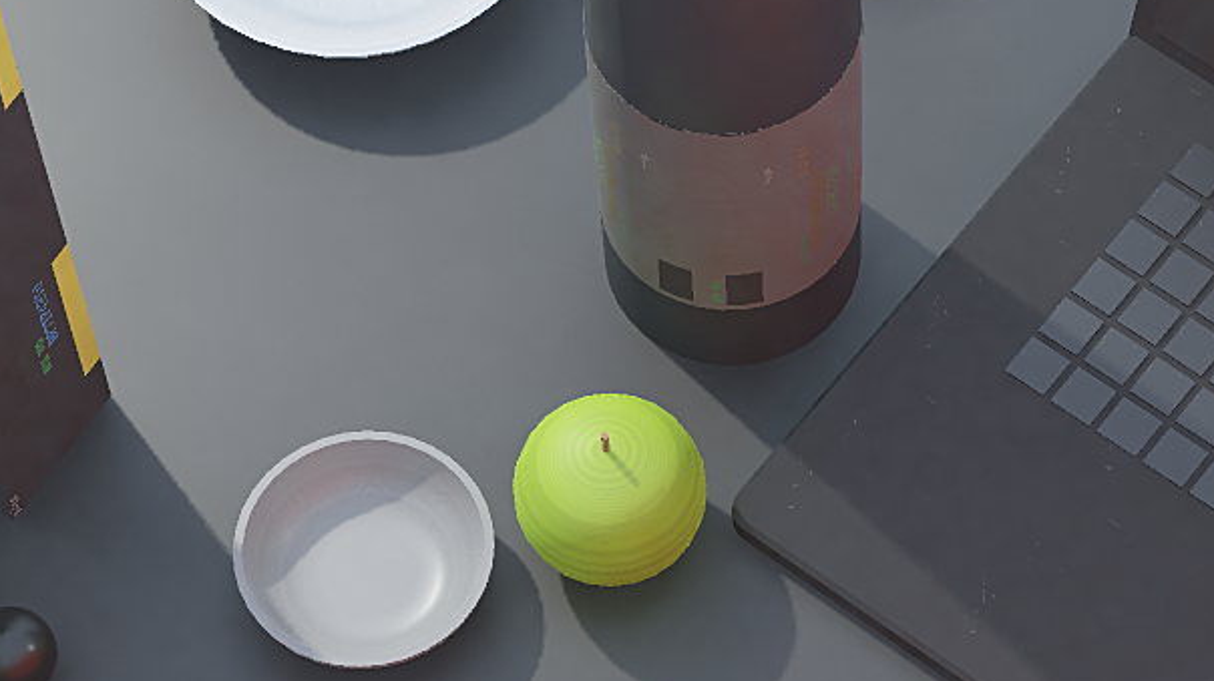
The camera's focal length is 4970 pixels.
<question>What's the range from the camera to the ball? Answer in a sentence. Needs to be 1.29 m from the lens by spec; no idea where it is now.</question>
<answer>The ball sits 1.61 m from the camera.</answer>
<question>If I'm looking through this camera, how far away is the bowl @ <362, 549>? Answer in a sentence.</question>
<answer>The distance from the camera to the bowl @ <362, 549> is 1.65 m.</answer>
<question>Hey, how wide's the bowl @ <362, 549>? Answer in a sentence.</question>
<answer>The bowl @ <362, 549> has a width of 0.09 m.</answer>
